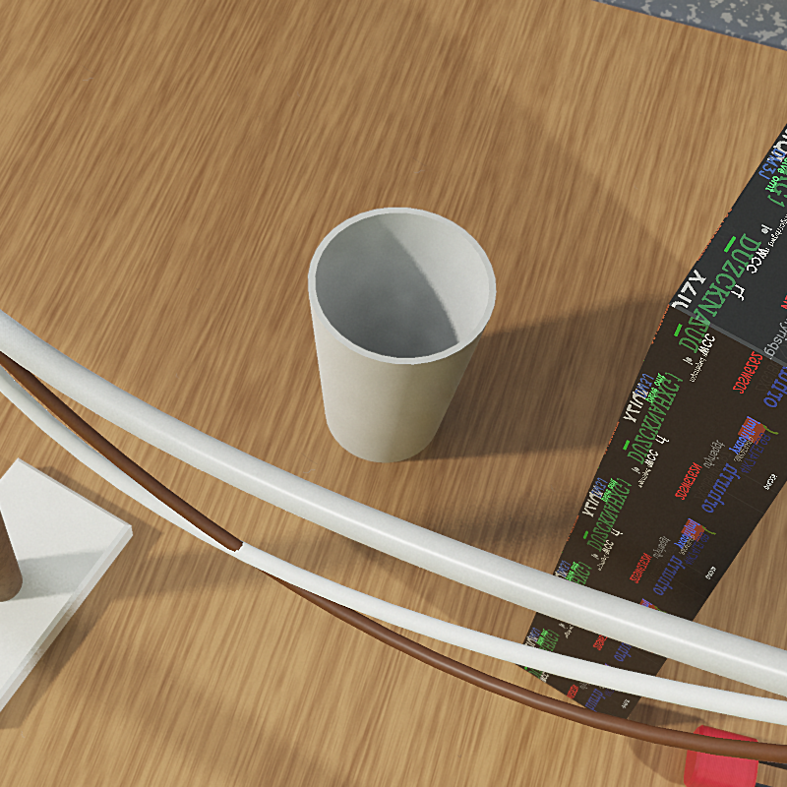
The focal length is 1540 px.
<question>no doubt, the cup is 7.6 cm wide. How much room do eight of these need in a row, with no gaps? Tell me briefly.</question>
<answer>That comes to 60.8 cm.</answer>
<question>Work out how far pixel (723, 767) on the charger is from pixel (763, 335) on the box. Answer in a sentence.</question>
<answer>Measured in 3D, the distance from pixel (723, 767) on the charger to pixel (763, 335) on the box is 28.8 cm.</answer>
